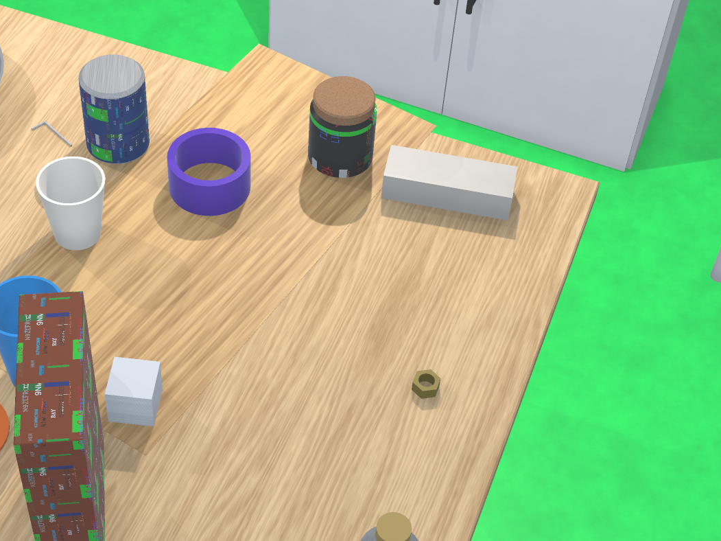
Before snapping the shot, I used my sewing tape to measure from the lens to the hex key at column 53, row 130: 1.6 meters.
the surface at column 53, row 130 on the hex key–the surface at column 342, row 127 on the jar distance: 0.34 meters
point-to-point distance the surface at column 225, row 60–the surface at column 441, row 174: 1.22 meters
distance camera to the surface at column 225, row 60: 2.68 meters
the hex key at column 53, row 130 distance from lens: 1.6 meters
